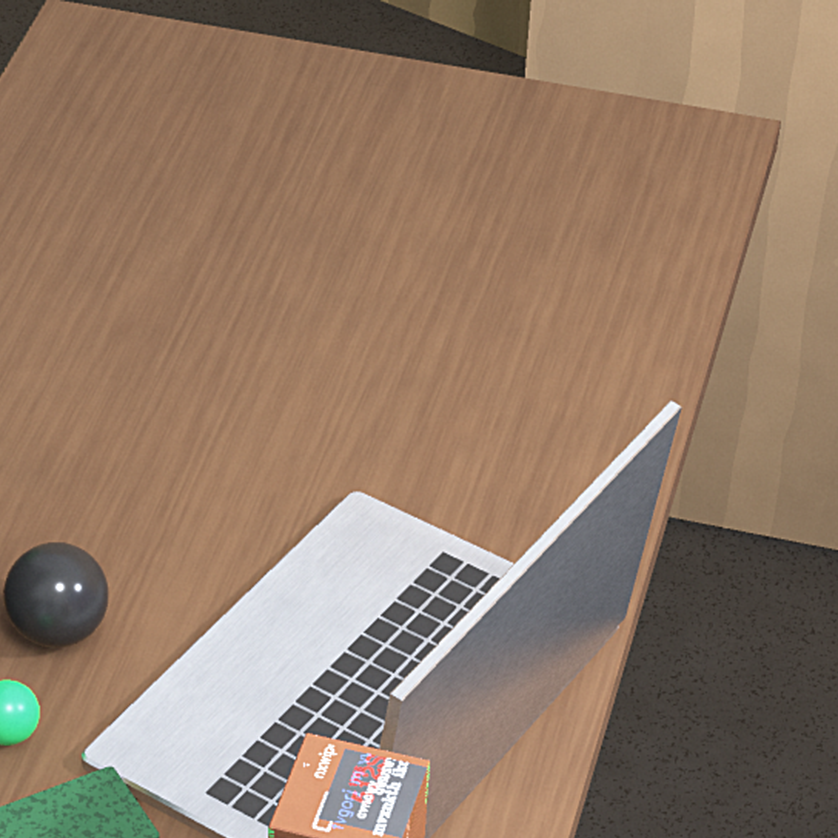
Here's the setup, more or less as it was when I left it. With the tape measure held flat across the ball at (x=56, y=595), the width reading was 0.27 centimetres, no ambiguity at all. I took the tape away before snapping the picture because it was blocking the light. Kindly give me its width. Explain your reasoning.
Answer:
0.27 centimetres can't be right, so I'll go by the picture.
Distance from the camera ≈ 206.5 cm
Opposite edges: (19, 632), (93, 558)
Apparent size = sqrt((93 - 19)^2 + (632 - 558)^2) = 105 px
Focal length ≈ 3300 px
Actual size = distance from the camera * apparent size / focal length = 206.5 * 105 / 3300 = 6.6 cm
